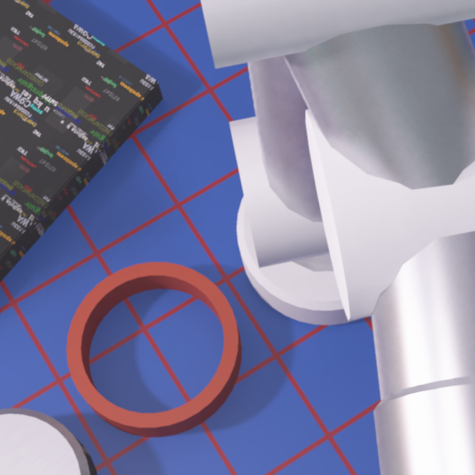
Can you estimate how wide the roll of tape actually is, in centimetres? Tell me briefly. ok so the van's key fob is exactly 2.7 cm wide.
Somewhere near 9.1 cm.
